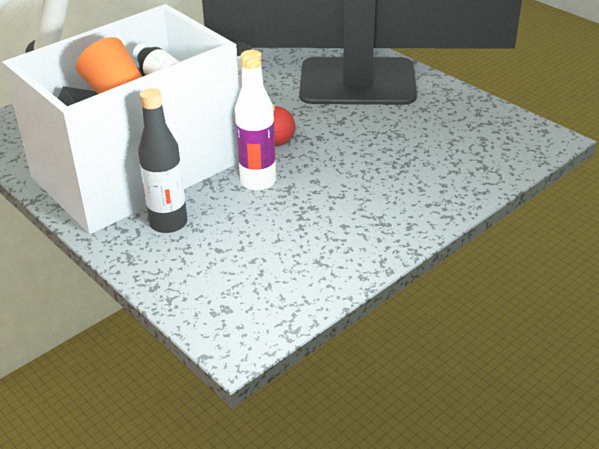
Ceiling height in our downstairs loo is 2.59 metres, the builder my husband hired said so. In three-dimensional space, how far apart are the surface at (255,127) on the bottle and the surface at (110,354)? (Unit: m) 1.2
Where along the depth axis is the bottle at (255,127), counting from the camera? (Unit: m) 1.34
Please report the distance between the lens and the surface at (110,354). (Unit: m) 2.34
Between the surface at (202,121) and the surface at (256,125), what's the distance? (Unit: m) 0.1
